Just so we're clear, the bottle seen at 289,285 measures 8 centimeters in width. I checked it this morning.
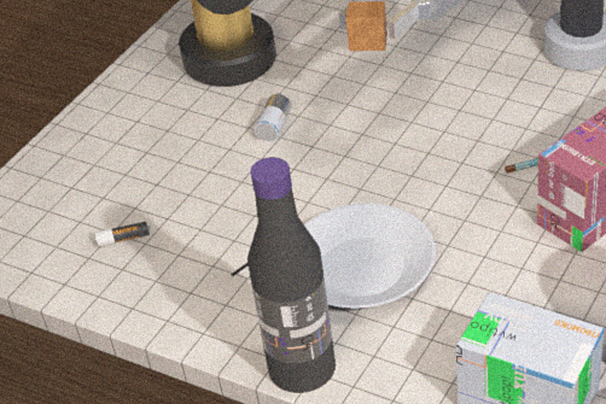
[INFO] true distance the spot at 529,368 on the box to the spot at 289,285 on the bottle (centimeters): 28.1
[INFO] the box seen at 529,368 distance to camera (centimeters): 147.2
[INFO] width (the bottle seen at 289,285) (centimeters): 8
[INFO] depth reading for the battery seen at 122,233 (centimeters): 177.9
